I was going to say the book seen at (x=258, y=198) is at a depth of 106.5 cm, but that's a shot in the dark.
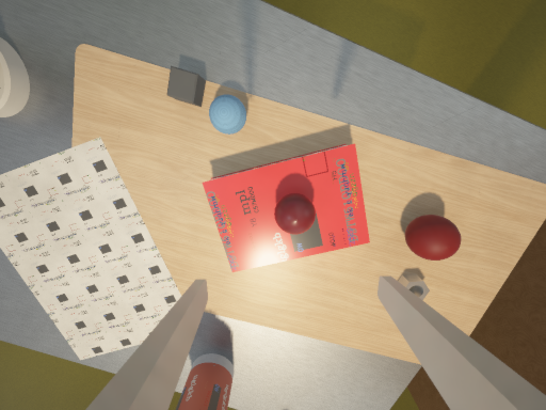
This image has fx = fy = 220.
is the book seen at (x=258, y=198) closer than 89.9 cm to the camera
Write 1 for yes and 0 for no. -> 1
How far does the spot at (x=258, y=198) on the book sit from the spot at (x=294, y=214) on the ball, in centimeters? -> 5.7
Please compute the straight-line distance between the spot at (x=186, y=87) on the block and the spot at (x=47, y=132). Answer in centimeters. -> 19.3
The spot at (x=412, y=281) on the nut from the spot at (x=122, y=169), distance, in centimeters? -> 40.3
